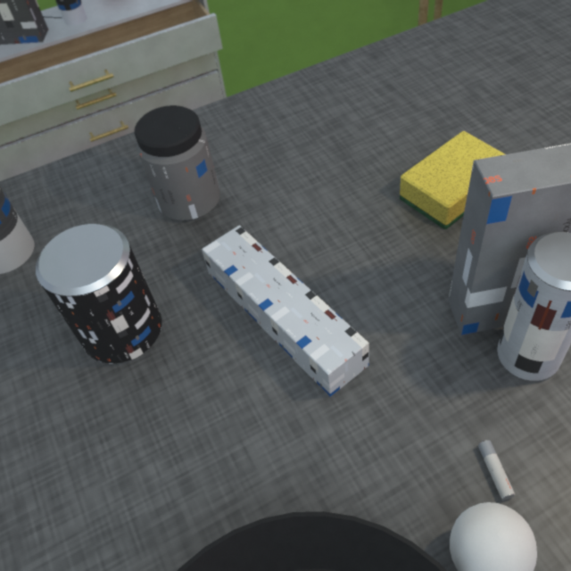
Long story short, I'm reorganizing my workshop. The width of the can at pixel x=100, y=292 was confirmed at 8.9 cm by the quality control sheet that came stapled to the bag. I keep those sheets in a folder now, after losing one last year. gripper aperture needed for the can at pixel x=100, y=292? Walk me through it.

Physical size: about 8.9 cm (from the question)
There's nothing to calculate: the width is 8.9 cm.
